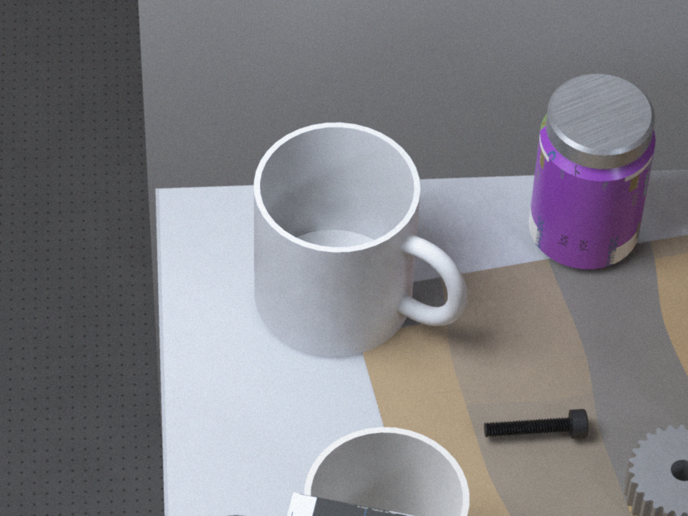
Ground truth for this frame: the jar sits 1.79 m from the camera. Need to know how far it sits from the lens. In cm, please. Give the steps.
Depth = 179.0 cm (given)
Answer: 179.0 cm
